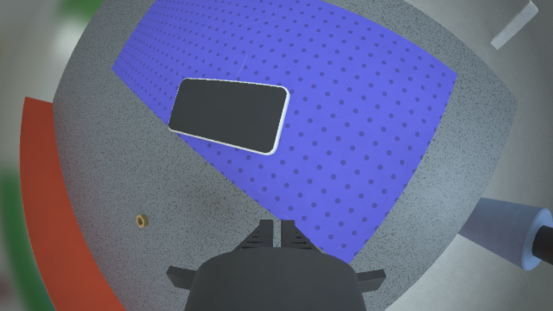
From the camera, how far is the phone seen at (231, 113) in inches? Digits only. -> 8.7
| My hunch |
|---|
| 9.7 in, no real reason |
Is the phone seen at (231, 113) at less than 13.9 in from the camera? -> Yes
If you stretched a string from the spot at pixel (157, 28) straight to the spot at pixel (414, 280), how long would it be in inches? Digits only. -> 21.7
